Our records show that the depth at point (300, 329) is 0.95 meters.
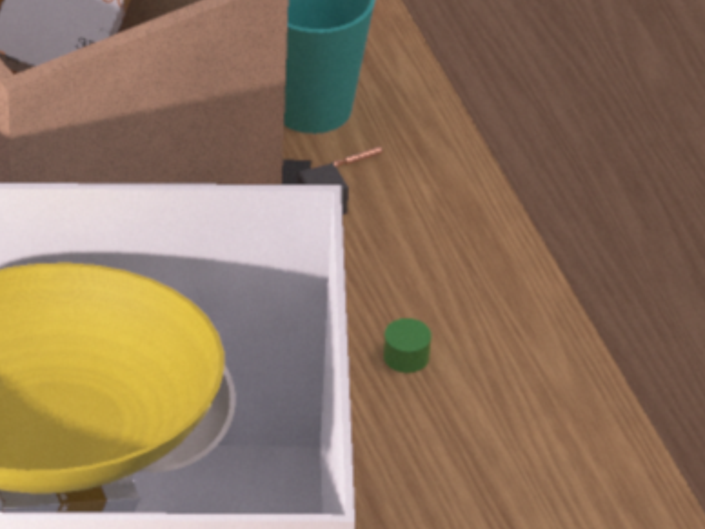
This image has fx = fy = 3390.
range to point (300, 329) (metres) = 0.95
